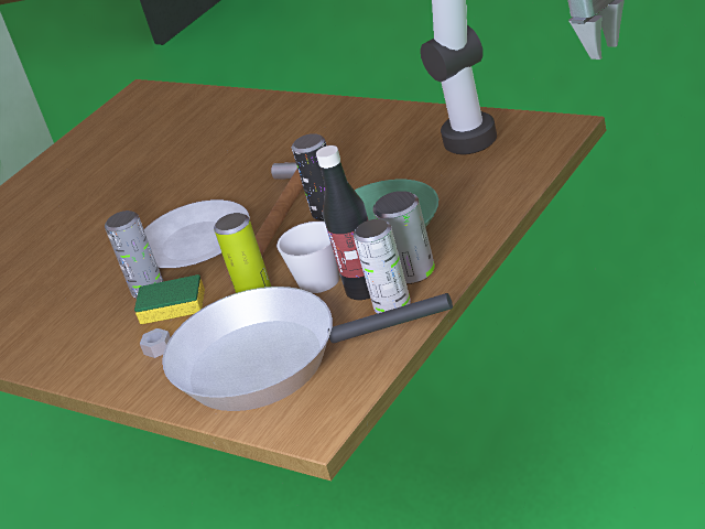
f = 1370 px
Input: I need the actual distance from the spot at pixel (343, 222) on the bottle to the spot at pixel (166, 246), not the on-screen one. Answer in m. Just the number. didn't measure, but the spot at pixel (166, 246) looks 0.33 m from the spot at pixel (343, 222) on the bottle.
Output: 0.43
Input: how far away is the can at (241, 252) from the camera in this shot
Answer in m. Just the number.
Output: 1.96
